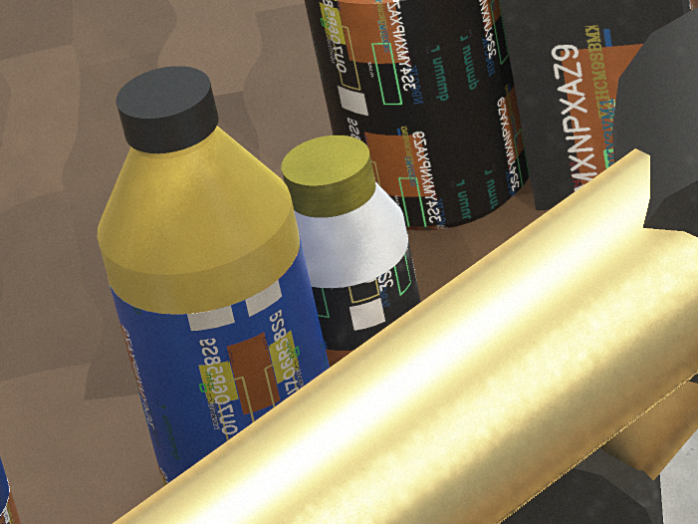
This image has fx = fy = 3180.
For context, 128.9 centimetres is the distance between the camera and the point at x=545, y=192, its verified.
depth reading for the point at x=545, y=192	128.9 centimetres
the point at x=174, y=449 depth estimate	114.3 centimetres
